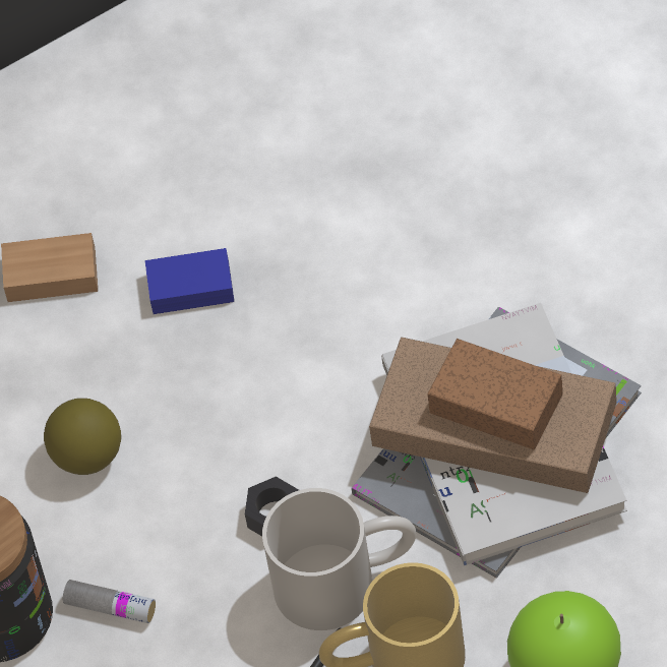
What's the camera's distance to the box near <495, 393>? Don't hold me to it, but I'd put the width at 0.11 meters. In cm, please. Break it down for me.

True size ≈ 5.8 cm
Opposite edges: (482, 430), (508, 356)
Apparent size = √((508 - 482)² + (430 - 356)²) = 78 px
Focal length ≈ 4050 px
Depth = focal length · true size / apparent size = 4050 · 5.8 / 78 = 301.2 cm
